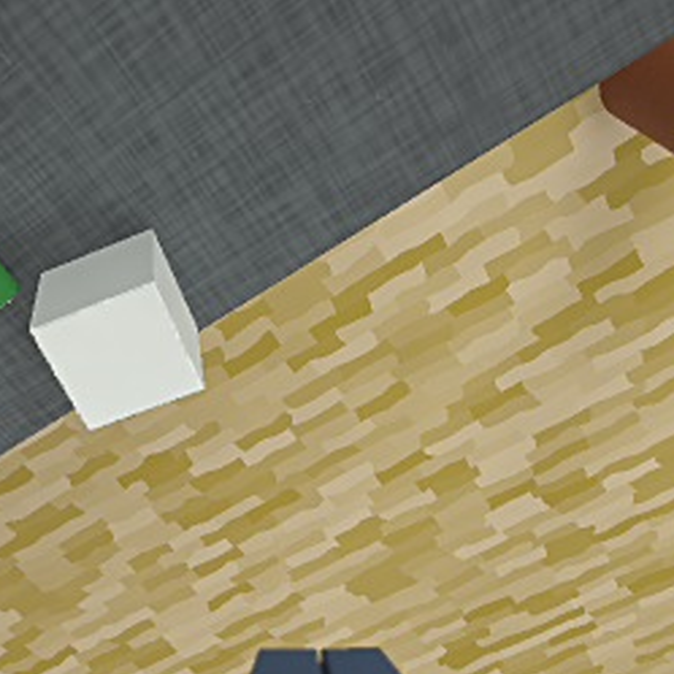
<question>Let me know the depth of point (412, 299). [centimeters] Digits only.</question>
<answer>98.5</answer>
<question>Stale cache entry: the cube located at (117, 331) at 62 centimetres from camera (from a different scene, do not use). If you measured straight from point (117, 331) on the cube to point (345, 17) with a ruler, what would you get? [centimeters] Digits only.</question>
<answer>9.6</answer>
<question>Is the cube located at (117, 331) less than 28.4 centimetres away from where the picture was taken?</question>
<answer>yes</answer>
